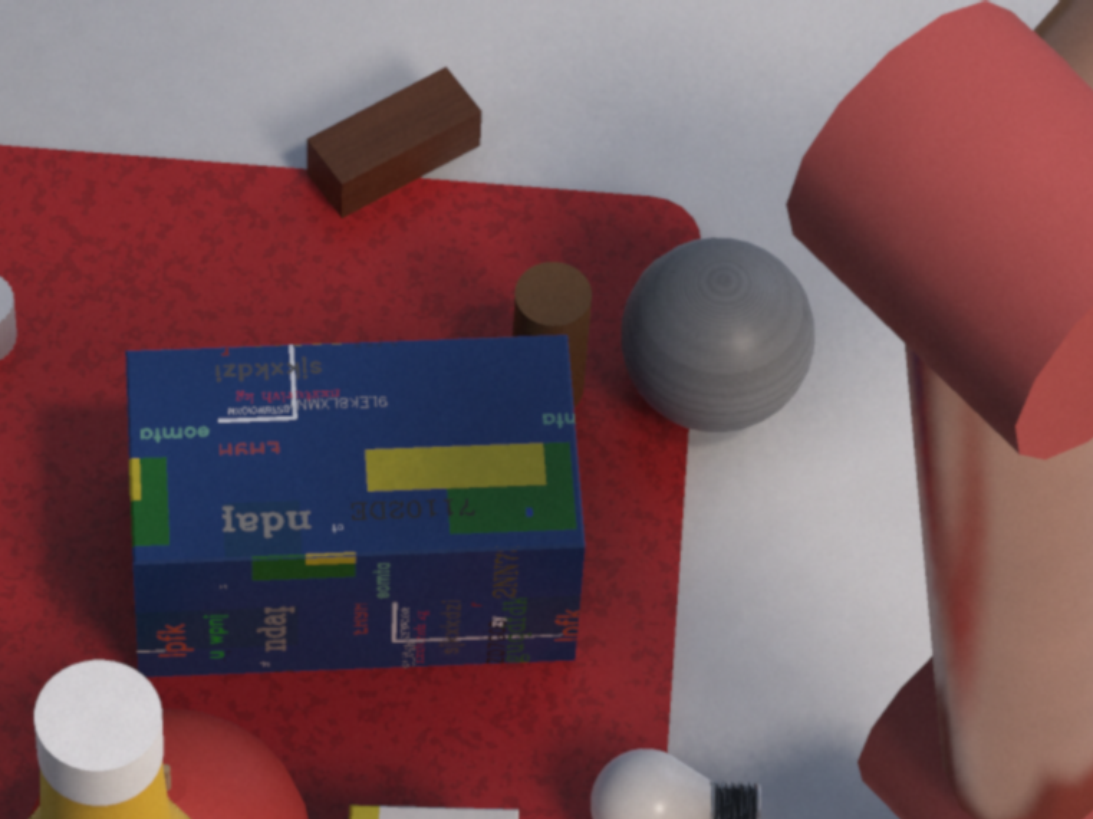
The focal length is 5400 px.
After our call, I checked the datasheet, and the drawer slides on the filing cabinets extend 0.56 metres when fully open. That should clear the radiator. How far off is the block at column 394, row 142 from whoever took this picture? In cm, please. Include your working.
Real size ≈ 5.4 cm
Edges: (315, 183), (473, 100)
Apparent size = √((473 - 315)² + (183 - 100)²) = 178 px
Distance from the camera = focal length × real size / apparent size = 5400 × 5.4 / 178 = 163.8 cm
